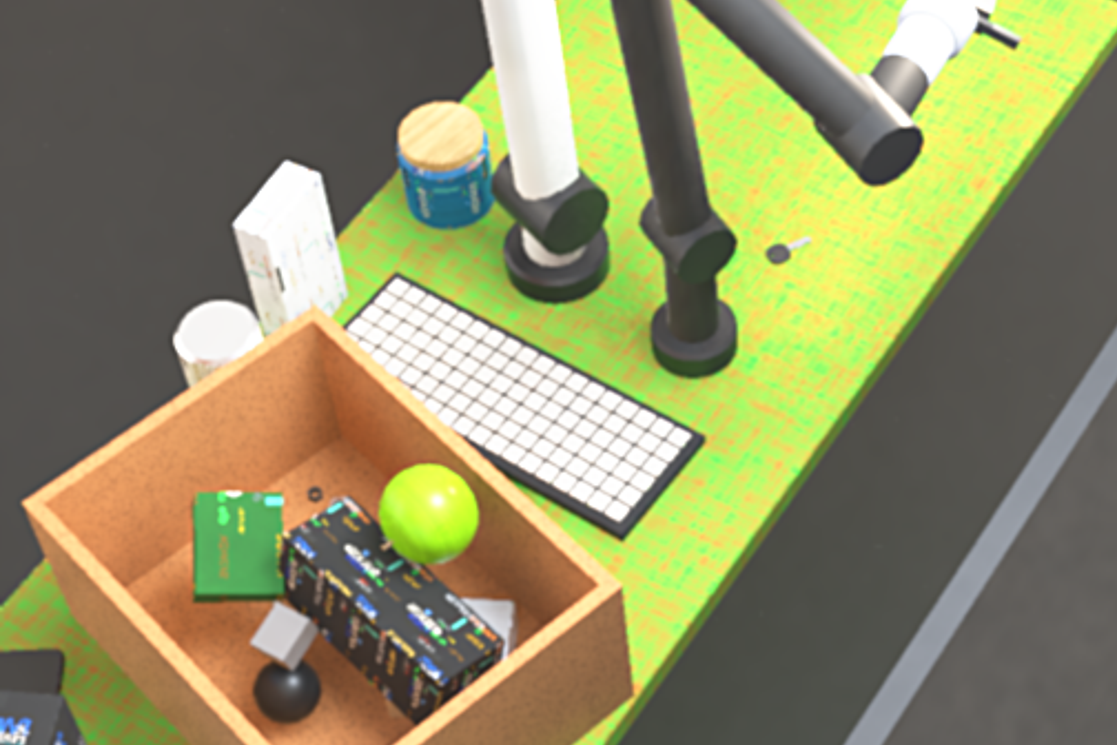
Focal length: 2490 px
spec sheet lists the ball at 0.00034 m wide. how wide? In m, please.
That 0.00034 m doesn't fit this picture. I'd estimate 0.05 m.
